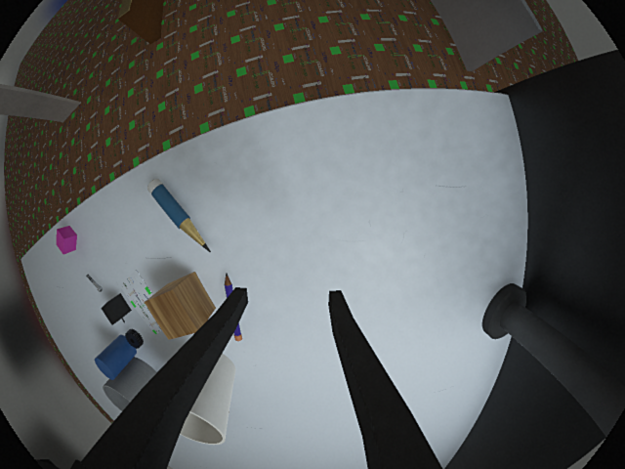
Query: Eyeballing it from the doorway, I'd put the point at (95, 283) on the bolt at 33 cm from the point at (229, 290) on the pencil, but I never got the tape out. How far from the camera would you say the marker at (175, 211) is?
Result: ~19.1 cm
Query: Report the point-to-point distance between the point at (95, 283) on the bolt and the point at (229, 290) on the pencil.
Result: ~24.7 cm
